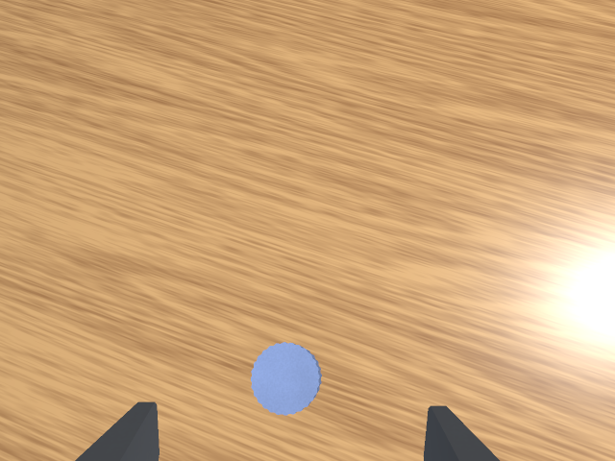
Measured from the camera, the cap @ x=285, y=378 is 16.8 centimeters away.
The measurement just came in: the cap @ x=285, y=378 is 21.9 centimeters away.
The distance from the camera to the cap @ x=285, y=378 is 21.9 centimeters.
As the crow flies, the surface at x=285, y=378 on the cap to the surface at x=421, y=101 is 20.1 centimeters.
